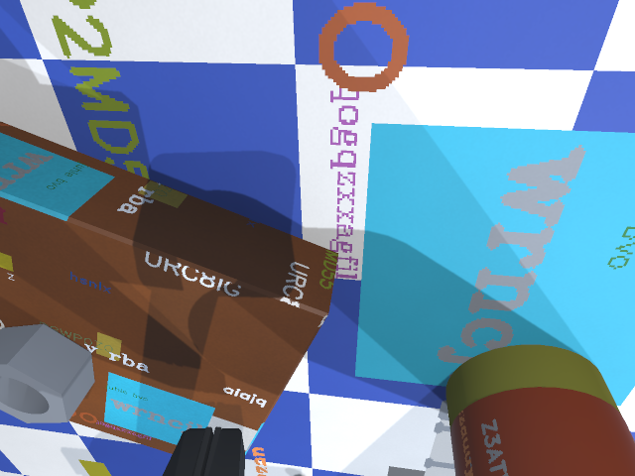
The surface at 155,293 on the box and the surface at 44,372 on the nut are 3.9 cm apart.
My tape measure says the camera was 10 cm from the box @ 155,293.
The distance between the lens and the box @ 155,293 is 10 cm.
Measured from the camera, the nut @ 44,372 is 10.7 cm away.
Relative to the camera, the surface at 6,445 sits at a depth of 22.9 cm.
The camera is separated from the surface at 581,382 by 11.7 cm.
